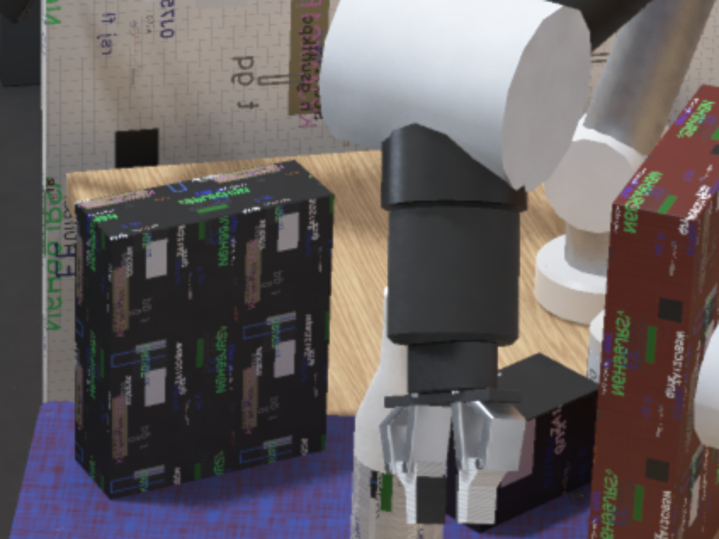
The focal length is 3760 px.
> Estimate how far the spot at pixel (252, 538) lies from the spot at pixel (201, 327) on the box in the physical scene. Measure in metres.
0.15
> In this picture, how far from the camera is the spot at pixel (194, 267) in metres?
2.53
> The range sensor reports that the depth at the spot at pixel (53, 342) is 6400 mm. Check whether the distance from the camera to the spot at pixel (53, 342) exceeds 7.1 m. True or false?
false
